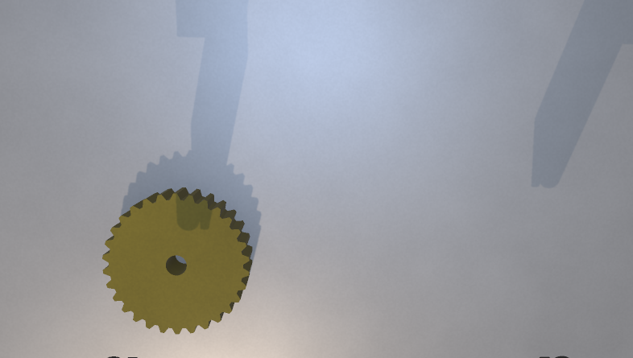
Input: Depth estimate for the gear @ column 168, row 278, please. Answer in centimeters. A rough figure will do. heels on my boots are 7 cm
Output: around 14 cm
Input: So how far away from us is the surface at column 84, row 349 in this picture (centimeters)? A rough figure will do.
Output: around 16 cm
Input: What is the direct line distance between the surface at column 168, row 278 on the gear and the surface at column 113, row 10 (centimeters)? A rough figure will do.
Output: around 8 cm
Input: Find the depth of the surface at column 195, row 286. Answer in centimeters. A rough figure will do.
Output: around 14 cm
